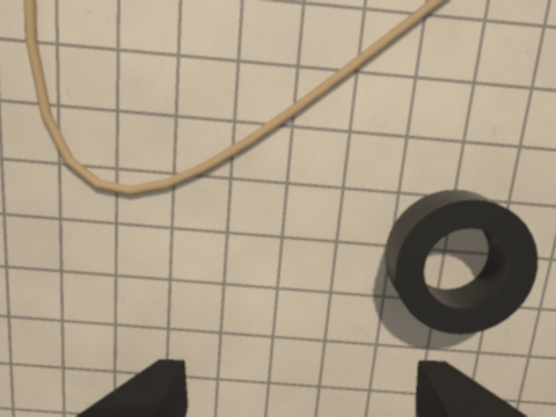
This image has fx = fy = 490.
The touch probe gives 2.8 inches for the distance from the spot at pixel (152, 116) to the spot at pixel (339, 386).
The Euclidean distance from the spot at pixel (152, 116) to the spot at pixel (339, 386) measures 2.8 inches.
